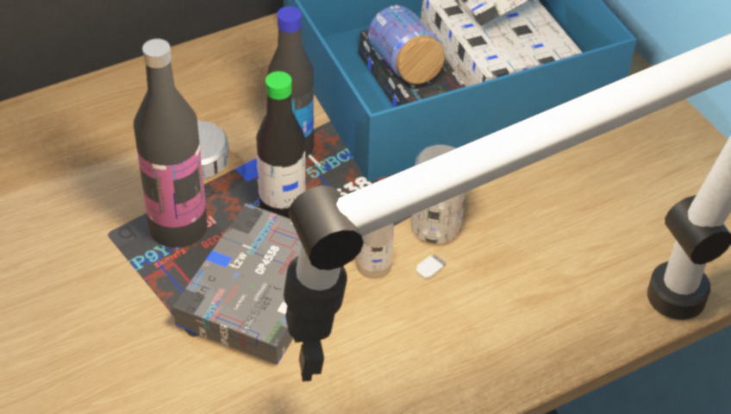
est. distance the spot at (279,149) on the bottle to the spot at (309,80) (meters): 0.14
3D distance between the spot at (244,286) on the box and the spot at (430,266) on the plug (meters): 0.24
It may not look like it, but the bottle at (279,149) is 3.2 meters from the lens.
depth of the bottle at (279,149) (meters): 3.2
